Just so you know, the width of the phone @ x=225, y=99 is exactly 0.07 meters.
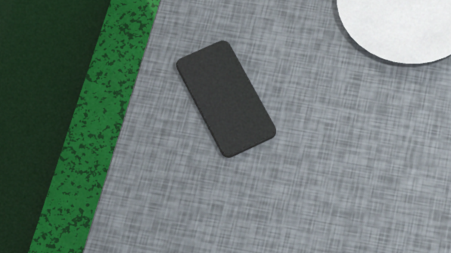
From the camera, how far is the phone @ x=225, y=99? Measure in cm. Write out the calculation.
Physical size ~ 7.0 cm (from the question)
Edge pixels: (200, 111), (251, 84)
Size in pixels = sqrt((251 - 200)**2 + (111 - 84)**2) = 58 px
Focal length ~ 1310 px
Depth = focal length * physical size / size in pixels = 1310 * 7.0 / 58 = 158.1 cm
